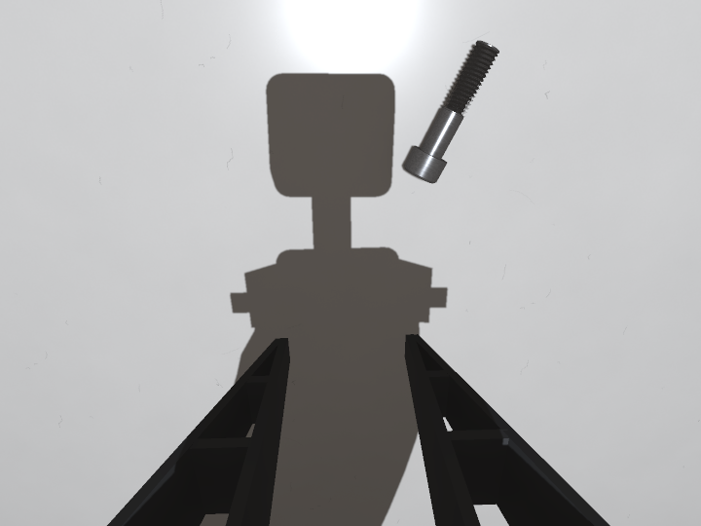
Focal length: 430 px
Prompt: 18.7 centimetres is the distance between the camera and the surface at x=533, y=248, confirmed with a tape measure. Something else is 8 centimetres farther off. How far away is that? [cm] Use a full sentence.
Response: It works out to 26.7 centimetres.

